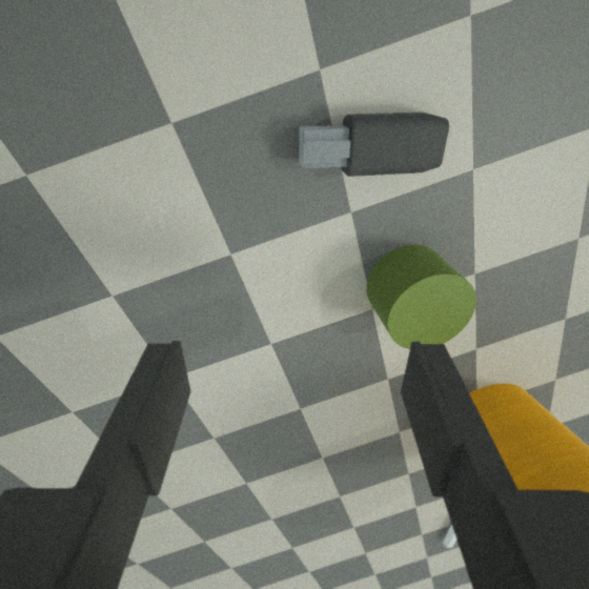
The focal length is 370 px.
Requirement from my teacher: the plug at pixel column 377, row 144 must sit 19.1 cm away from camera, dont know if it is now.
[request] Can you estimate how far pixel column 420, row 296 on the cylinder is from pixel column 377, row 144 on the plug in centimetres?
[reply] Looks like 5.6 cm.
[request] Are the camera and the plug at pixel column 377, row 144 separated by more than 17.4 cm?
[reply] nope
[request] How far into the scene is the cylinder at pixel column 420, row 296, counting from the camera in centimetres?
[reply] It's 13.8 cm away.
